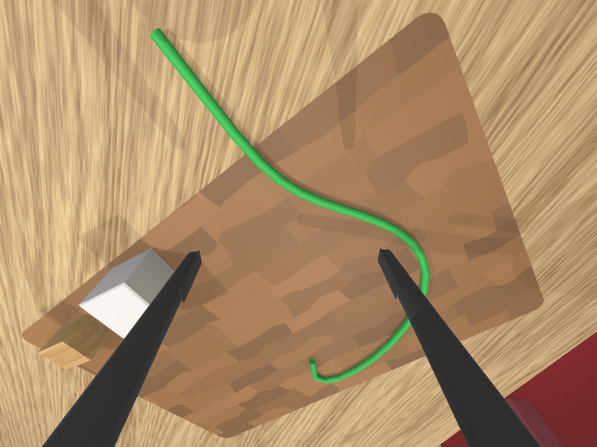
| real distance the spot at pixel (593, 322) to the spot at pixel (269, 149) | 367 millimetres |
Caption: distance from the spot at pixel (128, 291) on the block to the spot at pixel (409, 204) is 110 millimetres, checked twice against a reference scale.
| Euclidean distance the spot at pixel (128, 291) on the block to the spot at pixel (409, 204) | 110 millimetres |
